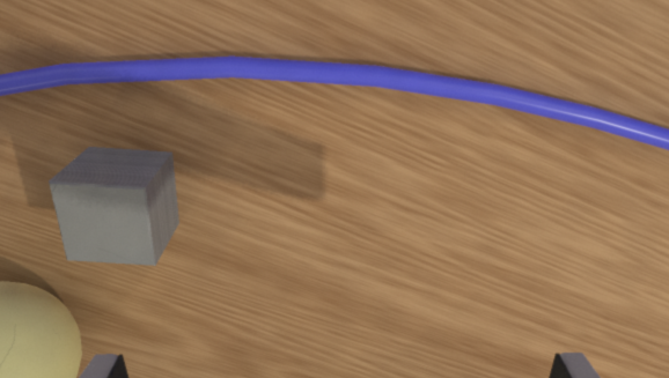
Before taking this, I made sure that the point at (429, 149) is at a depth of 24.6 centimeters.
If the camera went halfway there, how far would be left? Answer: Going by the figure you gave, it's 12.3 centimeters.
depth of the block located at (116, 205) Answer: That's 21.7 centimeters.
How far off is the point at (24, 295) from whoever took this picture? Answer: Depth: 25.3 centimeters.
